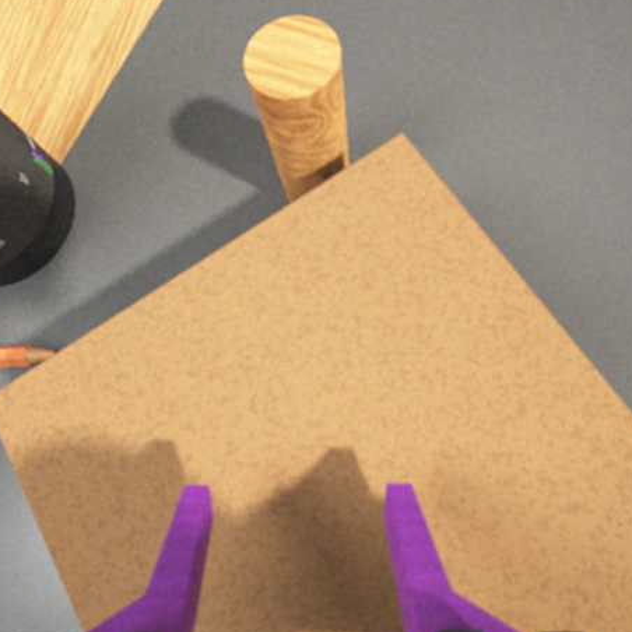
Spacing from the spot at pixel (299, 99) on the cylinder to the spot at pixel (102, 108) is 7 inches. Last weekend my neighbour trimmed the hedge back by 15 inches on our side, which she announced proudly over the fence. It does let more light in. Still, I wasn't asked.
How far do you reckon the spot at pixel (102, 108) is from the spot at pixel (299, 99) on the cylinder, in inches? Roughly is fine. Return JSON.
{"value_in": 7}
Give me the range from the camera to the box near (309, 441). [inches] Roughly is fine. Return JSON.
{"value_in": 7}
